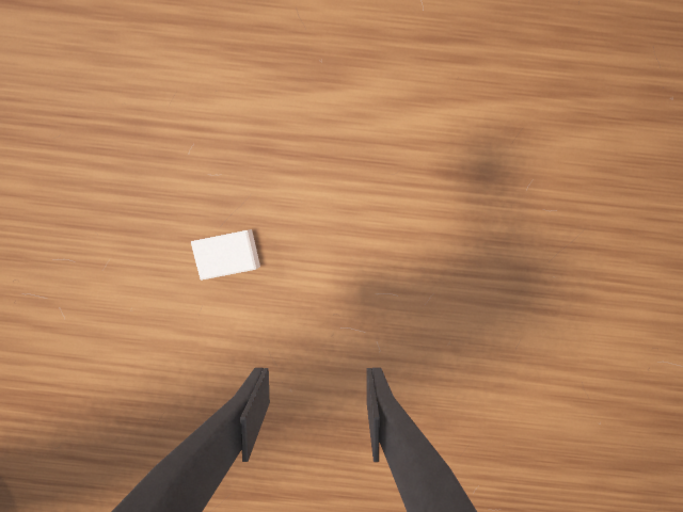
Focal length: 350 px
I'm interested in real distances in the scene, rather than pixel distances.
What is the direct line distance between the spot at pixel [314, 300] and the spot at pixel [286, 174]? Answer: 0.092 m
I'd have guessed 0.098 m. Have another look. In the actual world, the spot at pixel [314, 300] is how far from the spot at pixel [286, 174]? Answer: 0.092 m
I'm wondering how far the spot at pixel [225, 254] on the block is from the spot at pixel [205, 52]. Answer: 0.136 m
